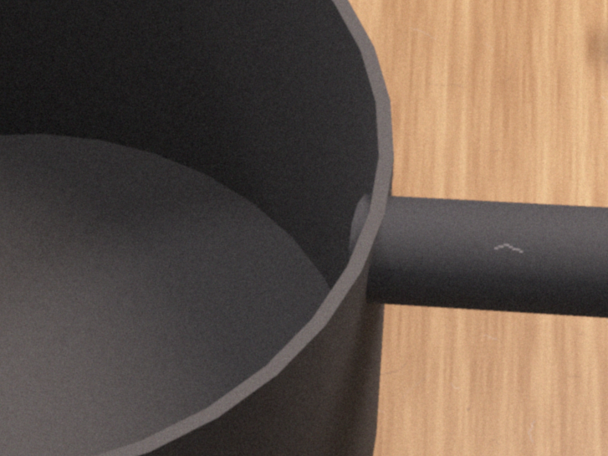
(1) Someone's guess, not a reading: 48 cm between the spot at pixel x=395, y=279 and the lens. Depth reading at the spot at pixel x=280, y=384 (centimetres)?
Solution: 63 cm.
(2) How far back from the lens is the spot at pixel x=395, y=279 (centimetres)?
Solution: 64 cm.
